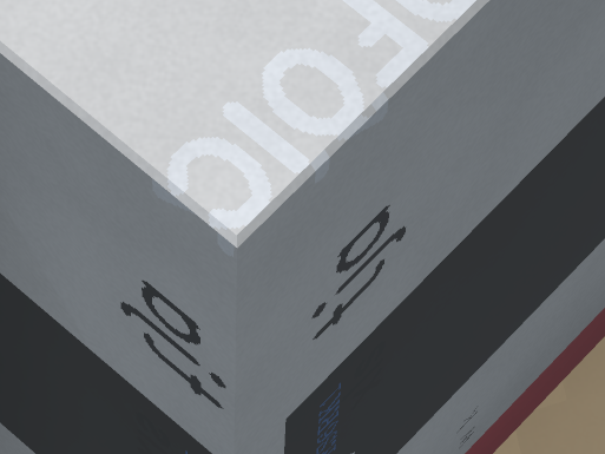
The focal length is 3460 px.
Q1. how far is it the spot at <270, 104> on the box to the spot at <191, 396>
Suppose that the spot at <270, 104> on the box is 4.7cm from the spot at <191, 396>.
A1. From what you told me, 4.7cm.

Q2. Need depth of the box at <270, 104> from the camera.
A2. It's 33cm away.

